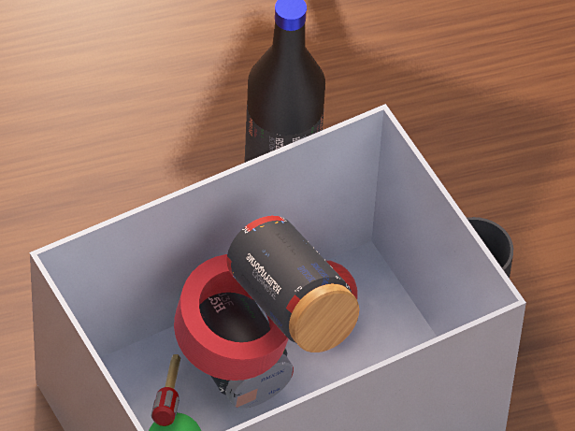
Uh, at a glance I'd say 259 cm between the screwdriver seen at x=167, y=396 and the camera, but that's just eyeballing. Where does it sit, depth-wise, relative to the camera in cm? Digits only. 319
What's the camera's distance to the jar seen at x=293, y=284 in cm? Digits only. 308
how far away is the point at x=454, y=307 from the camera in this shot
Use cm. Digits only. 324
